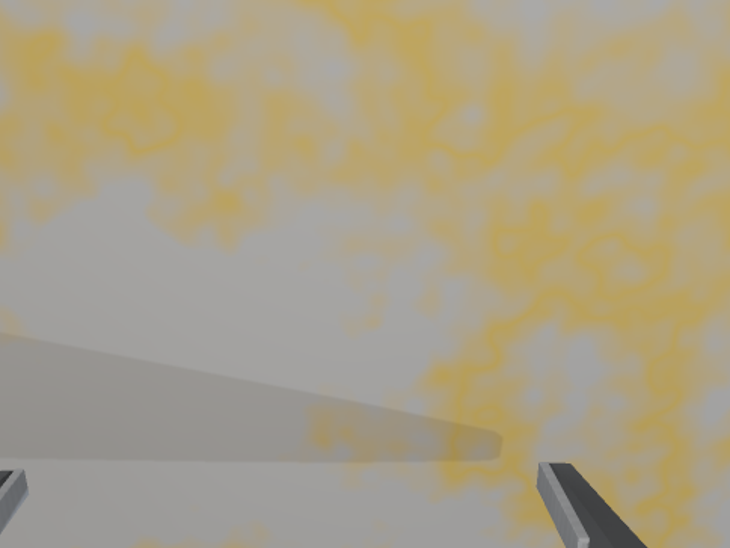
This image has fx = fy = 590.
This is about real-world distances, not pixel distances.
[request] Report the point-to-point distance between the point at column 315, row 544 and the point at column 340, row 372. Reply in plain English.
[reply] It's about 4 cm.
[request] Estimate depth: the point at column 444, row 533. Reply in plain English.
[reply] Close to 11.9 cm.
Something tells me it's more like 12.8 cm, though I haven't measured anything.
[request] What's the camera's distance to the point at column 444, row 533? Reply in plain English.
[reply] Close to 11.9 cm.
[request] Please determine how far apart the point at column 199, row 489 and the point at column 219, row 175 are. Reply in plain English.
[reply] approx 6.2 cm
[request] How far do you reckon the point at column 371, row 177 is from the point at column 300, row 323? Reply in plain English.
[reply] I'd say 2.8 cm.
